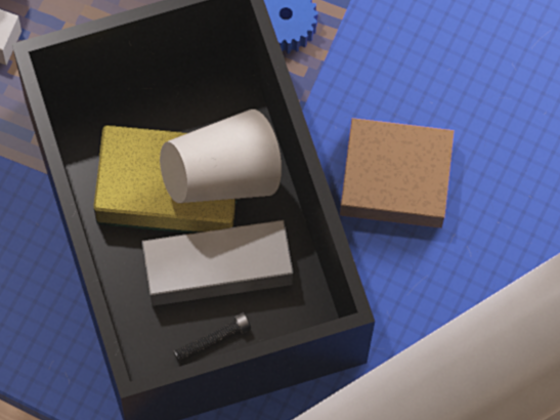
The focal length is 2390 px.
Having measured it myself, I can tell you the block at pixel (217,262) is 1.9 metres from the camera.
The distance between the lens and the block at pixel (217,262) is 1.9 metres.
